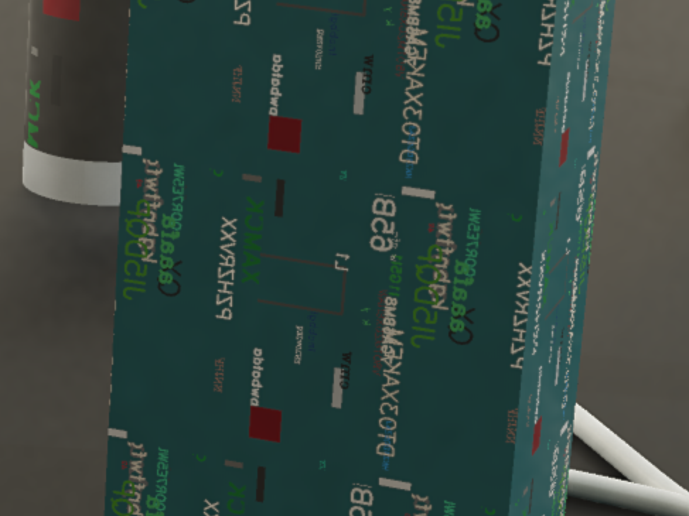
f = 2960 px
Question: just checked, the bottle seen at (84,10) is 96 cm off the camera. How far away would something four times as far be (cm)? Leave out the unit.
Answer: 384

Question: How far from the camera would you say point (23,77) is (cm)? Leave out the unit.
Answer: 113.9

